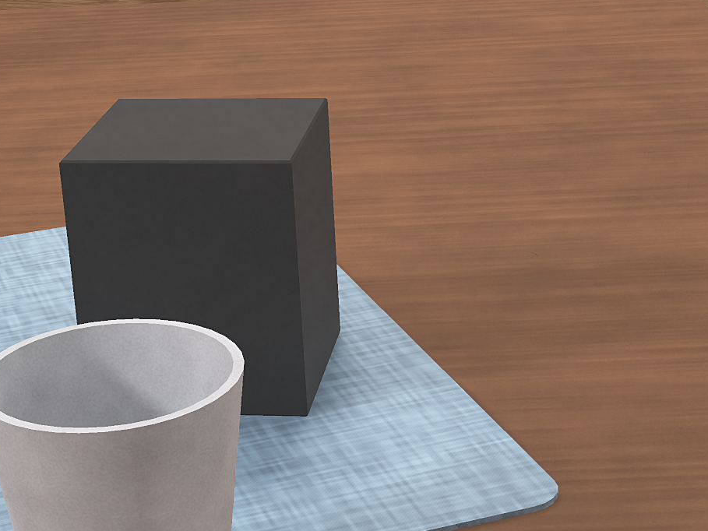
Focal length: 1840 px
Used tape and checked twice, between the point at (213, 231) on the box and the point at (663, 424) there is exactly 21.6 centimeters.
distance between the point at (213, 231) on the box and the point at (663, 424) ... 21.6 centimeters
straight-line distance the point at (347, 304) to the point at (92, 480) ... 35.9 centimeters
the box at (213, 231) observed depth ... 80.7 centimeters
